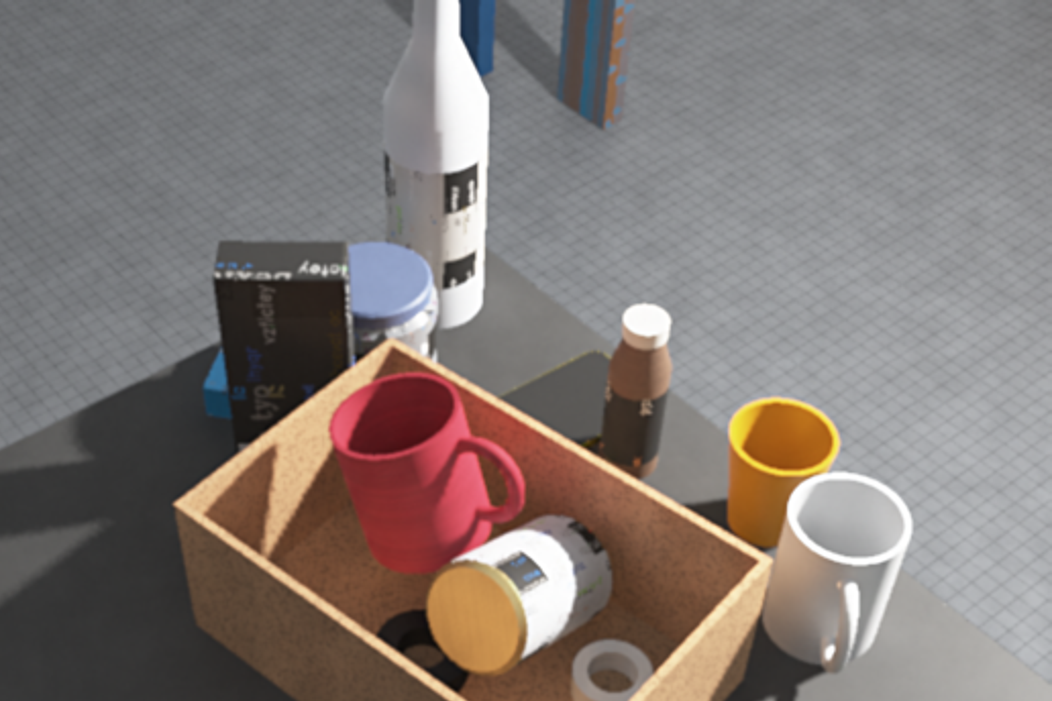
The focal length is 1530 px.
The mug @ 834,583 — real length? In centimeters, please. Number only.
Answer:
12.4
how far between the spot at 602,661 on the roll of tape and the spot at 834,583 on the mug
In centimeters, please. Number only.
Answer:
15.3
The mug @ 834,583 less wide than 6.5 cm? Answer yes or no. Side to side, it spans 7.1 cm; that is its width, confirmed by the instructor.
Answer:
No
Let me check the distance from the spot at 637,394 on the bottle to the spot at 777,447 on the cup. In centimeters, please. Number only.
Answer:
10.9
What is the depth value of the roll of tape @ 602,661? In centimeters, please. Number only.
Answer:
98.3
